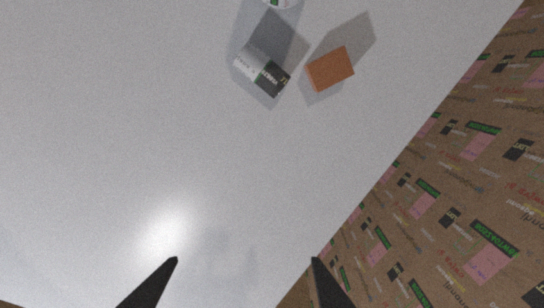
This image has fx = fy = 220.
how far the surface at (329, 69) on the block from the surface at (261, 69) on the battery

~3 in

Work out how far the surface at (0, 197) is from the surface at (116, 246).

~7.2 in

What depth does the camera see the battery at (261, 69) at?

~9.6 in

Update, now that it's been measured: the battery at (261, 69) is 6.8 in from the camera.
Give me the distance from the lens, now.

6.8 in

